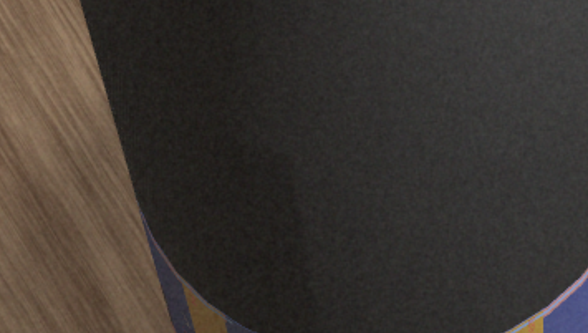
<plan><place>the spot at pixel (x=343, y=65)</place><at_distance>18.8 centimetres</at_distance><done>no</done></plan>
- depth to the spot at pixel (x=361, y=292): 53.8 centimetres
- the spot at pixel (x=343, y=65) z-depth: 48.4 centimetres
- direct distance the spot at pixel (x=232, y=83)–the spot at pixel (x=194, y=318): 10.5 centimetres
